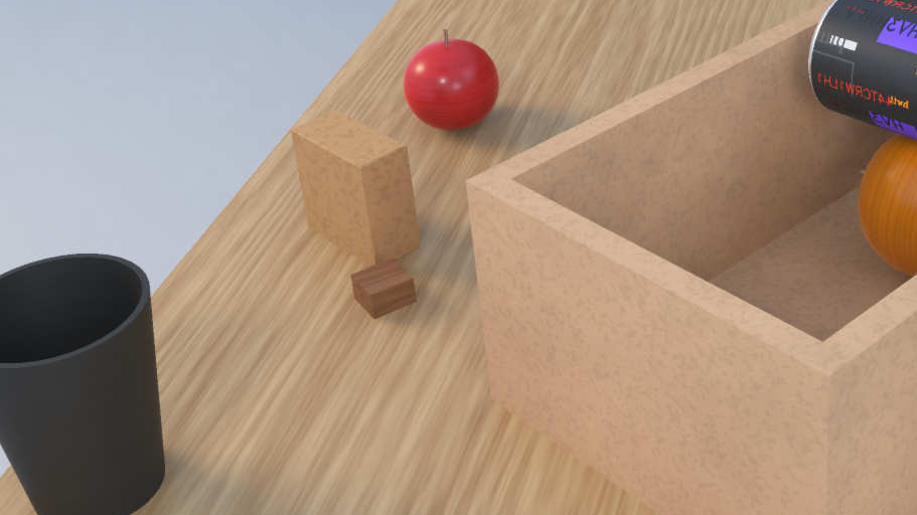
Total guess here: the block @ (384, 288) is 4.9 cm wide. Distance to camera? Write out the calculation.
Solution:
Physical size ≈ 3.1 cm
Edges: (356, 299), (412, 277)
Size in the image = √((412 − 356)² + (299 − 277)²) = 60 px
Focal length ≈ 1460 px
Distance = focal length × physical size / size in the image = 1460 × 3.1 / 60 = 75.4 cm
